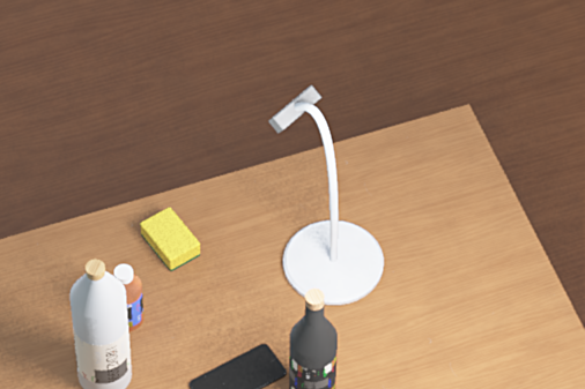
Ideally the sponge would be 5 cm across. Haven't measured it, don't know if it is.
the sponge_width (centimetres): 7
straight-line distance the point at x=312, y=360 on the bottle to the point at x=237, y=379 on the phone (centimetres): 22
